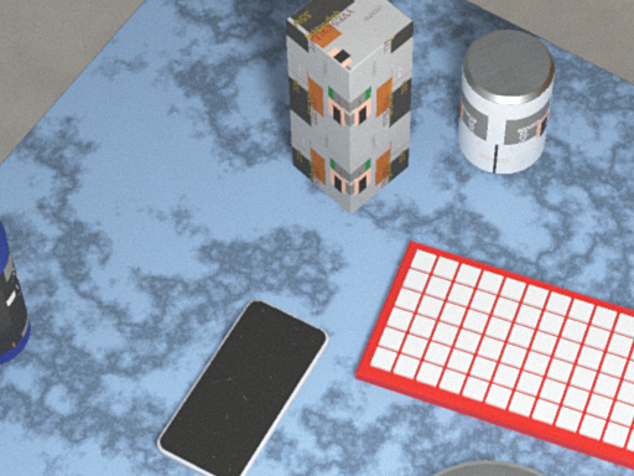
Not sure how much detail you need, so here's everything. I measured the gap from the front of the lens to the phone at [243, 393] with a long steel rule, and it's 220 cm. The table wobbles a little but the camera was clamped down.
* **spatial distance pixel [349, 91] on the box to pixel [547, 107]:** 27 cm
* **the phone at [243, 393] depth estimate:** 220 cm
